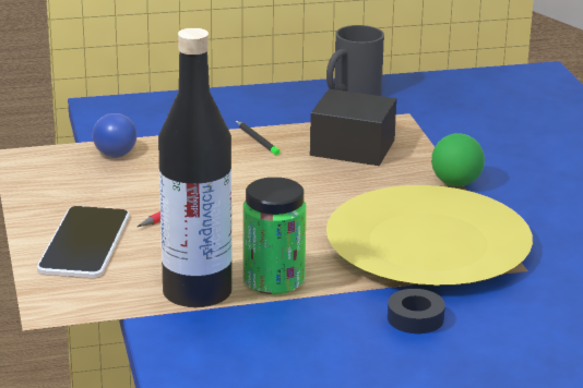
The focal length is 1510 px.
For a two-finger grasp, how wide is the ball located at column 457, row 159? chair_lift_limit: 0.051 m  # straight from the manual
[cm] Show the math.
Depth ≈ 187.8 cm
Endpoints: (431, 159), (484, 159)
Apparent span = 484 − 431 = 53 px
Physical span = depth × apparent span / focal length = 187.8 × 53 / 1510 = 6.6 cm
